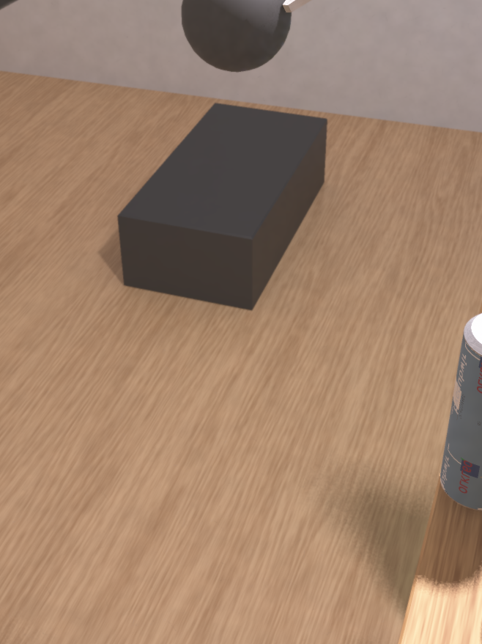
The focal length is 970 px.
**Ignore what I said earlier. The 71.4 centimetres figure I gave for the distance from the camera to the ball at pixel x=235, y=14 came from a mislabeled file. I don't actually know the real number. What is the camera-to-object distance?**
about 62.1 centimetres

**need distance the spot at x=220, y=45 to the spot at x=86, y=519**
about 138.4 centimetres

